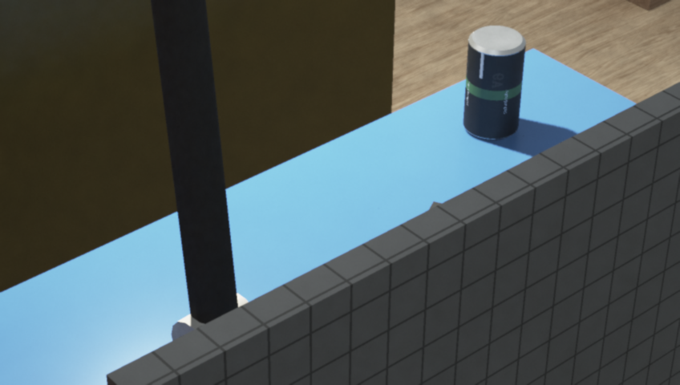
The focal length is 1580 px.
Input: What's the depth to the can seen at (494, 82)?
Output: 1819 mm.
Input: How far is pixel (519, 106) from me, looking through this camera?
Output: 1861 mm.
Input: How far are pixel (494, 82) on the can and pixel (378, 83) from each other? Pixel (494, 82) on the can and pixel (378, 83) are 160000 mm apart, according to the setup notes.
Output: I think there's been a mix-up: it looks like 509 mm, not 160000 mm.
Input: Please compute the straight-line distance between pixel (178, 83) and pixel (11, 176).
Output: 731 mm.
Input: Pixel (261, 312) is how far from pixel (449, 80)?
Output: 3036 mm.
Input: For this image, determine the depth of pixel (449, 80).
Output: 3710 mm.
